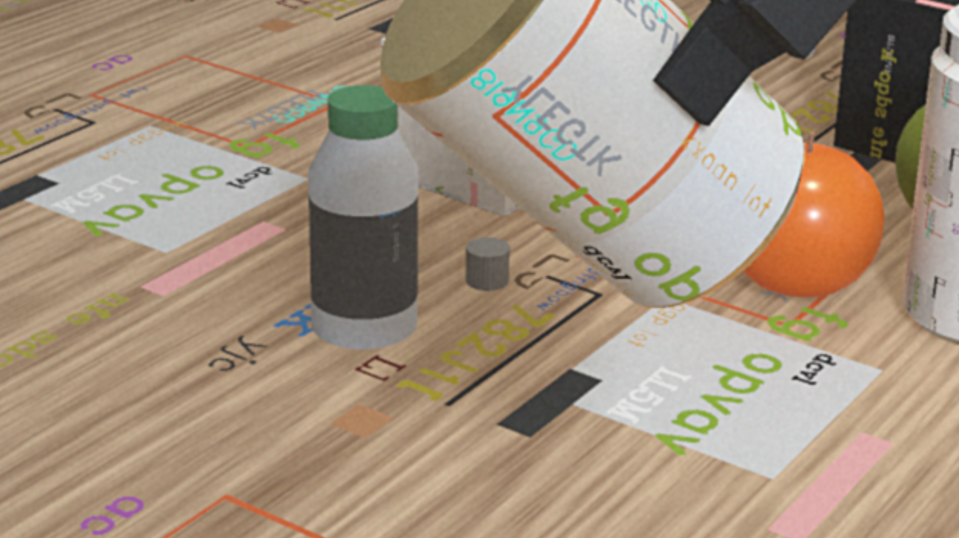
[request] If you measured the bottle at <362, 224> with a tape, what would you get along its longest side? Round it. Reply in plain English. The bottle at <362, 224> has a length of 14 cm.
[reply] No need to estimate: it's 14 cm.
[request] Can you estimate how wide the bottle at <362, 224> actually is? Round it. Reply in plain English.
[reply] 6 cm wide.
